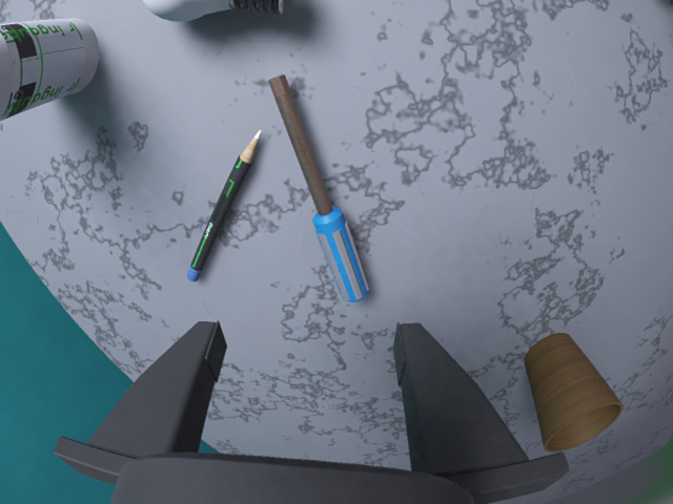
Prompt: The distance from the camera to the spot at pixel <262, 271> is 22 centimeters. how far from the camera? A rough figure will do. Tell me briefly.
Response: Depth: 22 centimeters.

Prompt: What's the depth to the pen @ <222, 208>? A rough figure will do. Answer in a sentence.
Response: The camera is 19 centimeters from the pen @ <222, 208>.

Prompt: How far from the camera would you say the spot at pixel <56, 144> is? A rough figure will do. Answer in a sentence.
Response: The camera is 17 centimeters from the spot at pixel <56, 144>.

